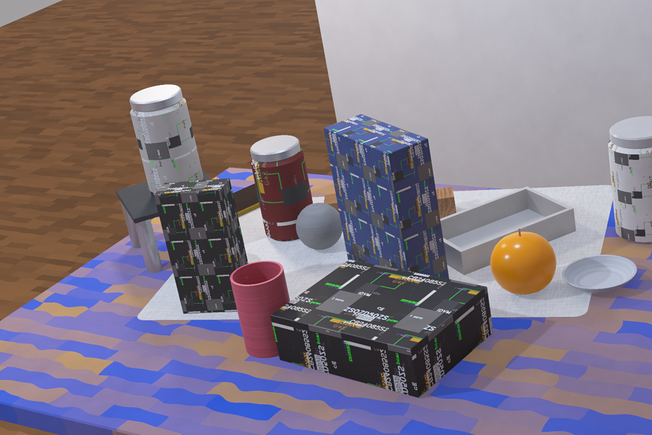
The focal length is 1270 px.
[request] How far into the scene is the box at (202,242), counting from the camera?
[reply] 1.64 m.
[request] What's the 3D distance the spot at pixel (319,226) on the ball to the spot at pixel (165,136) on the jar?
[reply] 0.25 m.
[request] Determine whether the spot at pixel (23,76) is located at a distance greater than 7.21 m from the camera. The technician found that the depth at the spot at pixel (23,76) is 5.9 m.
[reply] No.
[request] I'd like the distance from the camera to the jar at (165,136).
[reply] 1.78 m.
